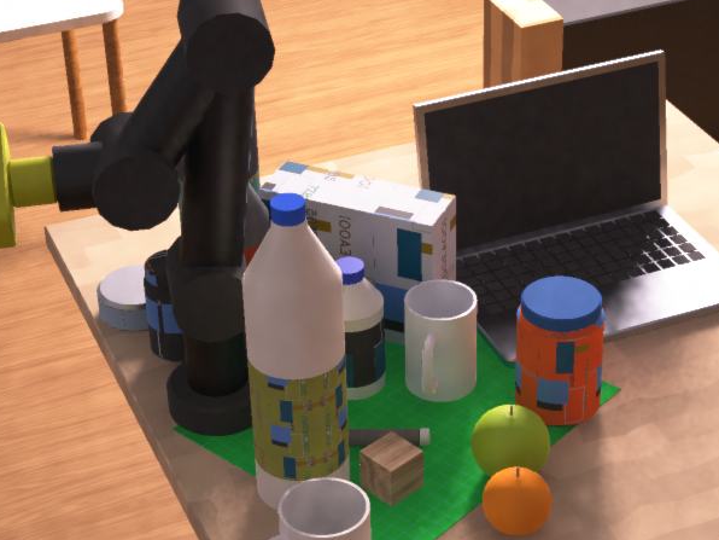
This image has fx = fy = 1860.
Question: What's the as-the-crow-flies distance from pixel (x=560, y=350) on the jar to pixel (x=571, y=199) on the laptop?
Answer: roughly 0.36 metres

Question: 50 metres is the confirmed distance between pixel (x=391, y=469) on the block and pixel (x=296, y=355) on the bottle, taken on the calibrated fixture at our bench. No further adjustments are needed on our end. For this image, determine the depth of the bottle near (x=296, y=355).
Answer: roughly 1.62 metres

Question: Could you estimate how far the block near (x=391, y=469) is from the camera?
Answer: roughly 1.7 metres

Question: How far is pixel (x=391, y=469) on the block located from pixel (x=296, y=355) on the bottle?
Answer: 50 metres can't be right. It looks like about 0.16 metres.

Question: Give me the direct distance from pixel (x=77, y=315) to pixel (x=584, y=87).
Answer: roughly 1.46 metres

